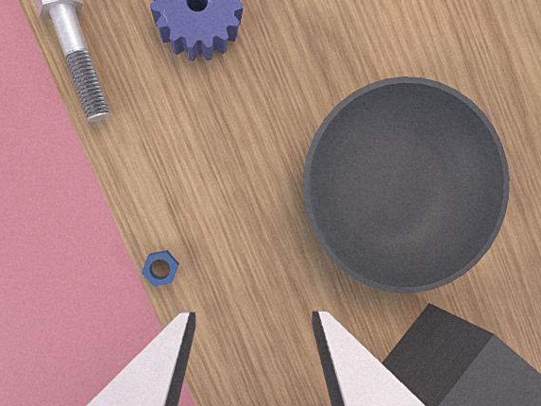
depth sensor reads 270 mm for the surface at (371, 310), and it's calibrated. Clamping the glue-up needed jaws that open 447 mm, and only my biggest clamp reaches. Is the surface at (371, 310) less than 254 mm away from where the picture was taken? no
